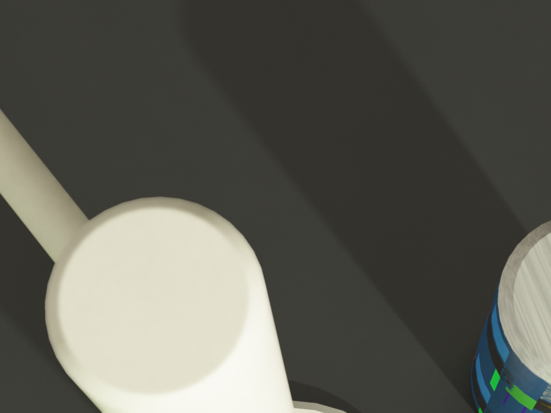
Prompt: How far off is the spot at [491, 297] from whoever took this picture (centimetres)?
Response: approx. 62.4 centimetres

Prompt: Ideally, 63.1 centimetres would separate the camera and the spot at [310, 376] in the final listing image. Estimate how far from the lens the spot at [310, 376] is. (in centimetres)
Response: approx. 62 centimetres

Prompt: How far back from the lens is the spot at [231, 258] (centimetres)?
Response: approx. 21.2 centimetres

